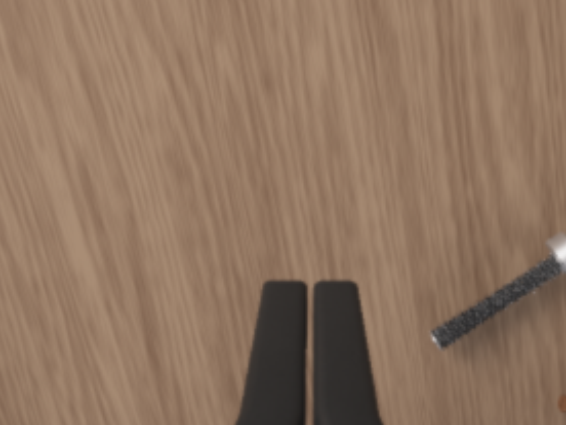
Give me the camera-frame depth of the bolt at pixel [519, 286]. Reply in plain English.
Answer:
I'd say 215 millimetres.
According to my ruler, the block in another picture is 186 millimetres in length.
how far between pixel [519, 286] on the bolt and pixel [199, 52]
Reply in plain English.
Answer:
About 125 millimetres, straight-line.
